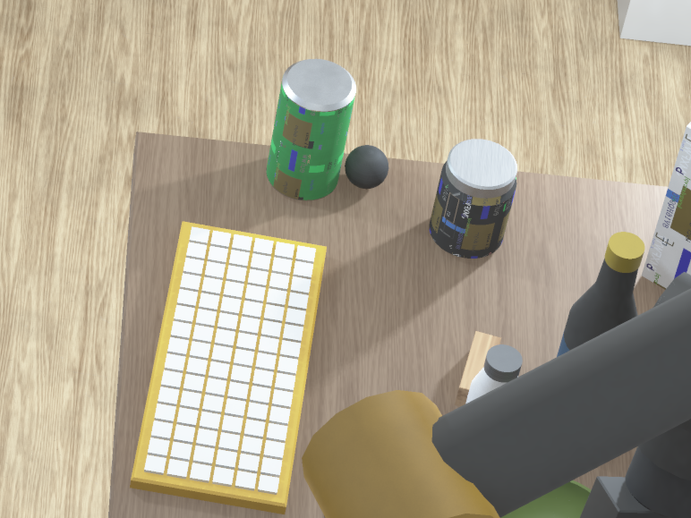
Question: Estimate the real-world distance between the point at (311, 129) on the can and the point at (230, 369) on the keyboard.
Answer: About 0.24 m.

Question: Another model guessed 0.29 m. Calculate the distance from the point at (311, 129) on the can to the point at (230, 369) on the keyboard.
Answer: About 0.24 m.

